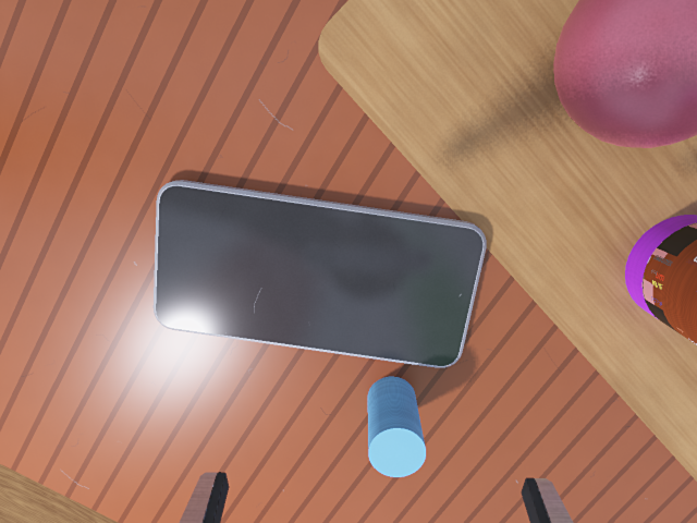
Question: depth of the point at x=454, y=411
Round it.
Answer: Roughly 0.26 m

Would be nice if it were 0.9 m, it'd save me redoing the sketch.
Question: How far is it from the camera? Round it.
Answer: Roughly 0.26 m

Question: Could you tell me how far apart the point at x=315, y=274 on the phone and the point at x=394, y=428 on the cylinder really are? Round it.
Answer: Roughly 0.08 m

